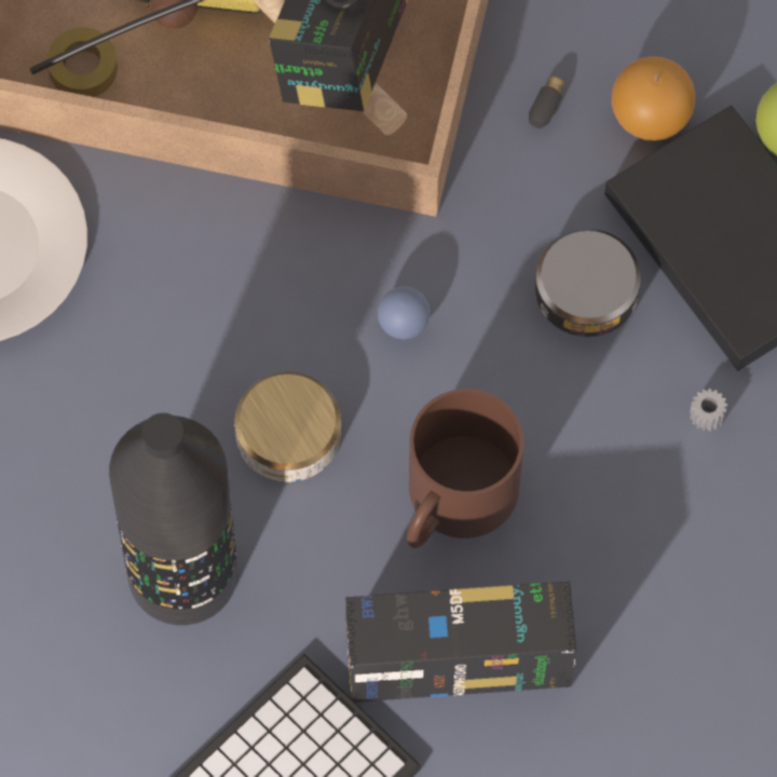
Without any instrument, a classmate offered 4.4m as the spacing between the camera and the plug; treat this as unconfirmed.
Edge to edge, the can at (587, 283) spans 0.08m.
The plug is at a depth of 3.24m.
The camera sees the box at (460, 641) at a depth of 2.99m.
